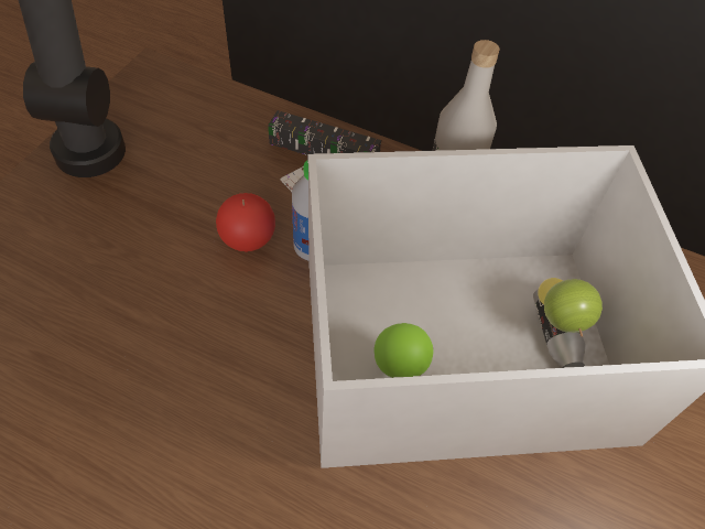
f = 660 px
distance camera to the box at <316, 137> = 104 cm
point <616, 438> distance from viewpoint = 79 cm
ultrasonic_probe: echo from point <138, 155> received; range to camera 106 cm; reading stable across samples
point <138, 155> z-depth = 106 cm
